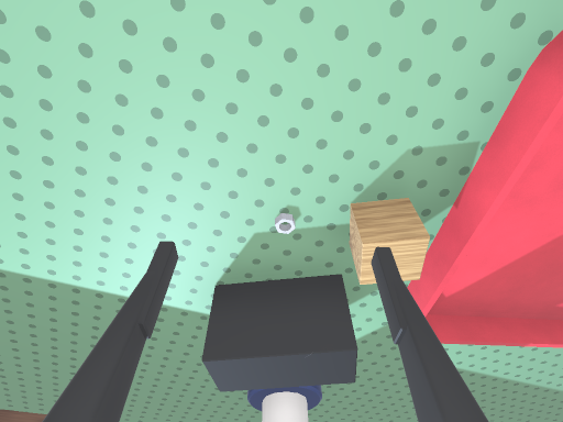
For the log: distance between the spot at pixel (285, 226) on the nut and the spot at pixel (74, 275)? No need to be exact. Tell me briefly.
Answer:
The distance is about 7 inches.
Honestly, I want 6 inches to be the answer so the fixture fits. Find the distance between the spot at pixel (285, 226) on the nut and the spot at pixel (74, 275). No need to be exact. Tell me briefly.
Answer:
They're about 7 inches apart.
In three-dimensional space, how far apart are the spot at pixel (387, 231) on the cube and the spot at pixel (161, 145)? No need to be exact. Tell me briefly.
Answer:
approx 6 inches
